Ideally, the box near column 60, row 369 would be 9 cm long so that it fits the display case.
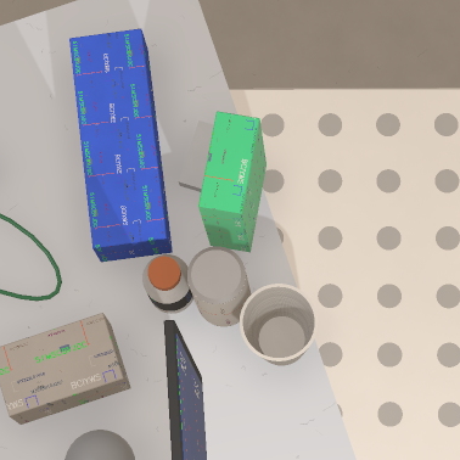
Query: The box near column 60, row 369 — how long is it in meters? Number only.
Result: 0.11
